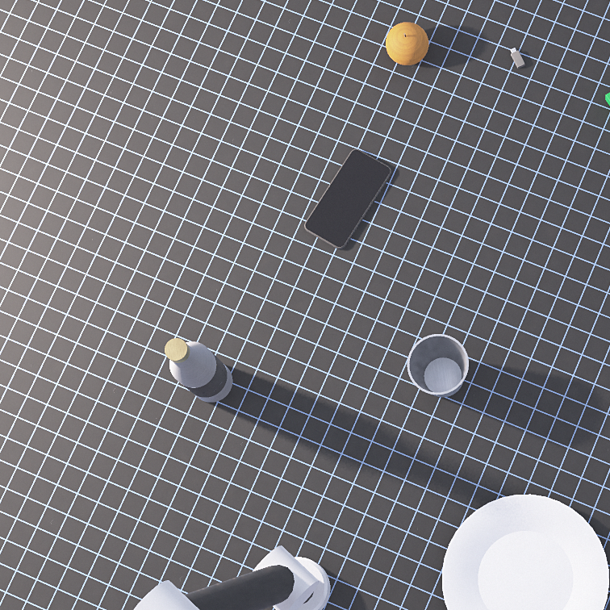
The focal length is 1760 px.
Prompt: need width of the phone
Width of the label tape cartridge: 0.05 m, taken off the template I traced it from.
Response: Approximately 0.07 m

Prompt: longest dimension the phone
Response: Approximately 0.14 m

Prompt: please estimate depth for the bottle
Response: Approximately 2.37 m

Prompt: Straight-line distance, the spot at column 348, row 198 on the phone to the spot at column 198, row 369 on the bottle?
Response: Approximately 0.37 m

